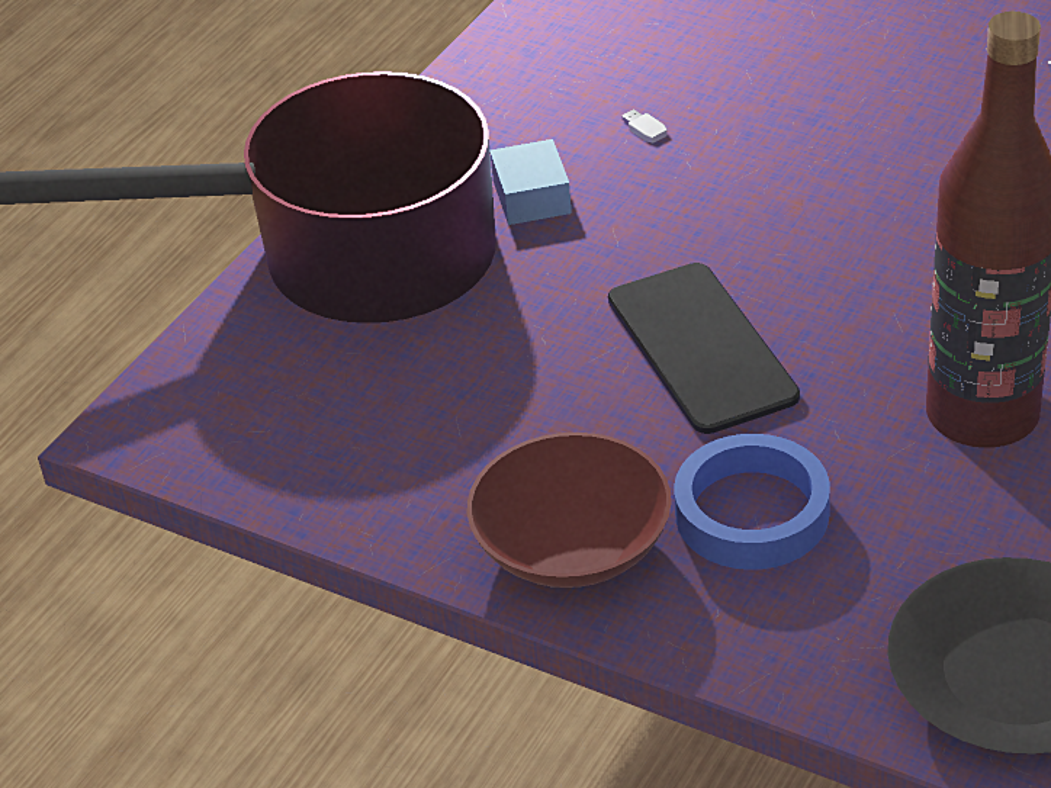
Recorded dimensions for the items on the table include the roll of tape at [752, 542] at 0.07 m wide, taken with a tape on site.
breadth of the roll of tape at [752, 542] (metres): 0.07
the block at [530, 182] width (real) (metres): 0.04
